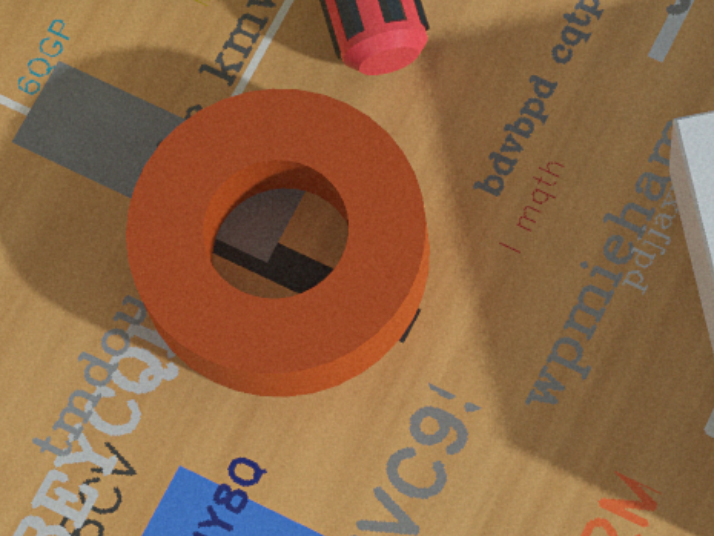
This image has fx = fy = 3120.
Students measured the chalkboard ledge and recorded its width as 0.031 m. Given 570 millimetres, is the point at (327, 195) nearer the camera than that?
no
